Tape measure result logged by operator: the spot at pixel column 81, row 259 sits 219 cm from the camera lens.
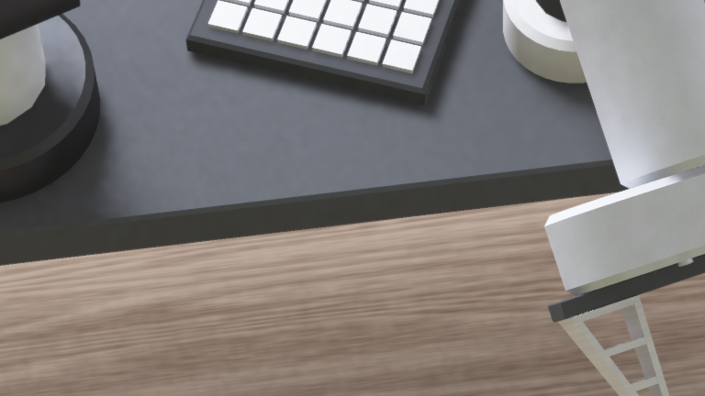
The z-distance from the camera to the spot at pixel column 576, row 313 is 85 cm.
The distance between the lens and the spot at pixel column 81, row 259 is 219 cm.
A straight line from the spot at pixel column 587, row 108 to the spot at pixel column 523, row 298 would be 79 cm long.
